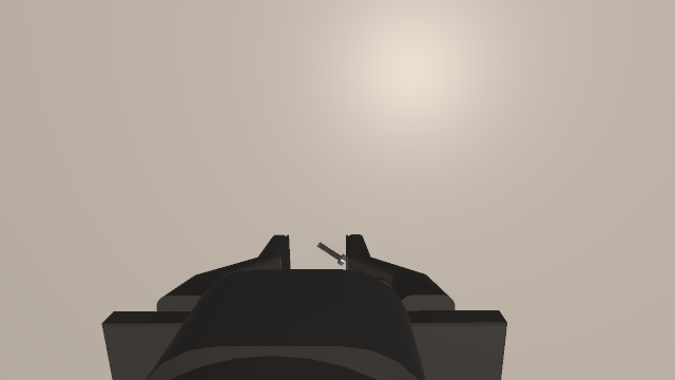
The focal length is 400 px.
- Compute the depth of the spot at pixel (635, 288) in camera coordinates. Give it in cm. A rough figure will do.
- around 21 centimeters
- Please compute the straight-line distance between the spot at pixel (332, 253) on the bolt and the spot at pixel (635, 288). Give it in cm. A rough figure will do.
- around 16 centimeters
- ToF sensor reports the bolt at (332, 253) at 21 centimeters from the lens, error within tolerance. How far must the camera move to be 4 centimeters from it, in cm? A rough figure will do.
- 17 centimeters
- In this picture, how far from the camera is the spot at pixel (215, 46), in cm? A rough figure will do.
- around 19 centimeters
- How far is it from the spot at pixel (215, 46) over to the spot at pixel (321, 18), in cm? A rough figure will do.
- around 5 centimeters
